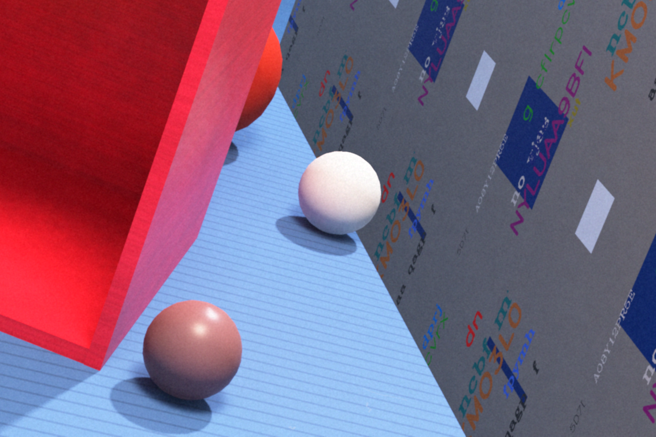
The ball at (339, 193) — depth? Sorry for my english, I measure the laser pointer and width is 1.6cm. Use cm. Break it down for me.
Physical size ~ 3.9 cm
Endpoints: (305, 169), (373, 216)
Size in the image = sqrt((373 - 305)**2 + (216 - 169)**2) = 83 px
Focal length ~ 1980 px
Distance from the camera = focal length * physical size / size in the image = 1980 * 3.9 / 83 = 93.0 cm
